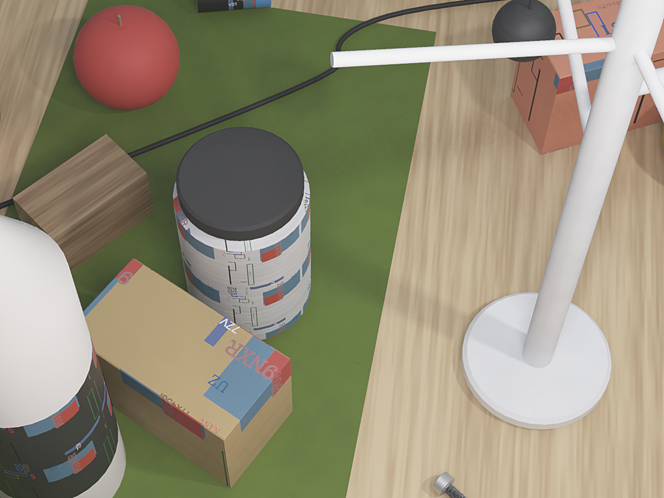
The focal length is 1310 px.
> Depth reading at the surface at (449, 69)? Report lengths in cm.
106.6 centimeters
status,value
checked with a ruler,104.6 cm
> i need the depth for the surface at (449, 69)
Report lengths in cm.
104.6 centimeters
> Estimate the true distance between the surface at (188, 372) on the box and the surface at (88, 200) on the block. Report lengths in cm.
17 centimeters
